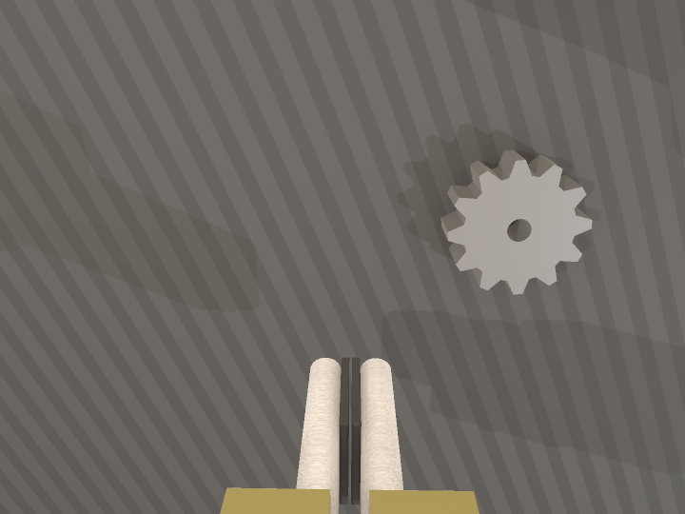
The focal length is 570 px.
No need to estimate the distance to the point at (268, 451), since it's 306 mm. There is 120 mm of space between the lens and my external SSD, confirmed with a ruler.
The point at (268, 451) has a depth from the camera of 306 mm.
